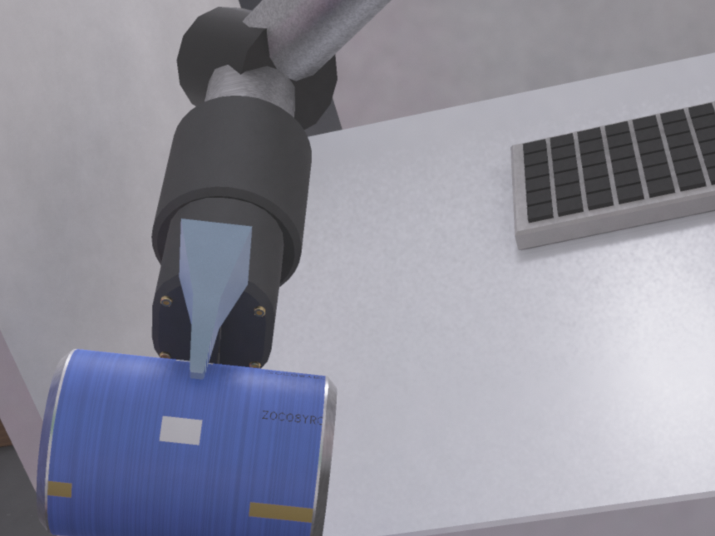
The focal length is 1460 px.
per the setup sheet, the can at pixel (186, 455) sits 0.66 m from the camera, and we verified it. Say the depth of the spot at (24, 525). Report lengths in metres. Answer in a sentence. The camera is separated from the spot at (24, 525) by 2.436 m.
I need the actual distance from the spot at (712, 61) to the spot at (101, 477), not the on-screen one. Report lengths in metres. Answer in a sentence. The spot at (712, 61) and the spot at (101, 477) are 0.835 m apart.
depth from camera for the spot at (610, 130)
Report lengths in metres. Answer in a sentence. The depth at the spot at (610, 130) is 1.202 m.
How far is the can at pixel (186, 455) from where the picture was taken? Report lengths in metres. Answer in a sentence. The can at pixel (186, 455) is at a depth of 0.66 m.
